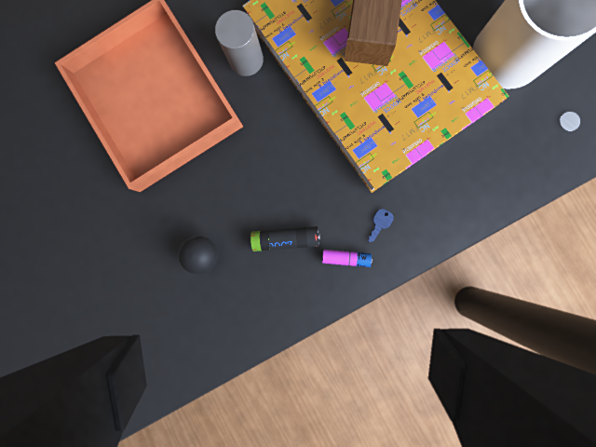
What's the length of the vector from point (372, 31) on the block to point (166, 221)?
They're about 28.4 centimetres apart.

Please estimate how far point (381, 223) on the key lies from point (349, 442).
Close to 91 centimetres.

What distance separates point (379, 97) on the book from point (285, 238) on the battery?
They're about 17.3 centimetres apart.

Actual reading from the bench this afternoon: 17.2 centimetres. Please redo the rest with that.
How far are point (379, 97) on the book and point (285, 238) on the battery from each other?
It comes to 17.2 centimetres.

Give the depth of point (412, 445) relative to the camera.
103.9 centimetres.

